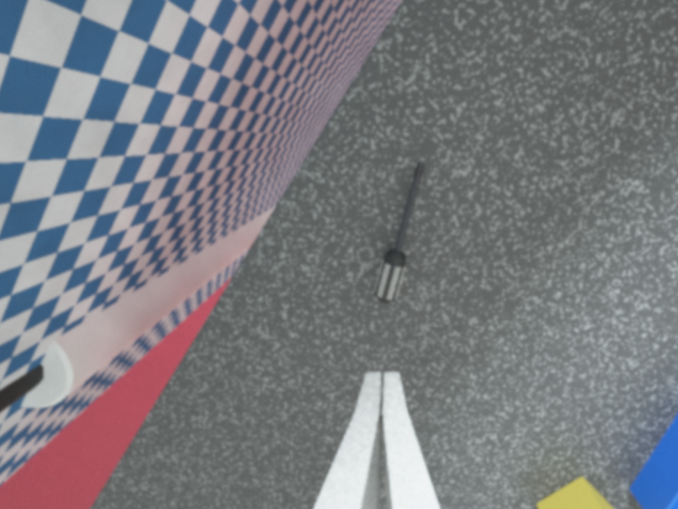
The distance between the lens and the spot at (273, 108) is 491 mm.
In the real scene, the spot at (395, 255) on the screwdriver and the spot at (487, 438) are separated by 215 mm, point to point.
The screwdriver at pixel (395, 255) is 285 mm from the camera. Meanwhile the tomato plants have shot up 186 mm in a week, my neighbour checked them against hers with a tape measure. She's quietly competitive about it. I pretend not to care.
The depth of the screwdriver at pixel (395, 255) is 285 mm.
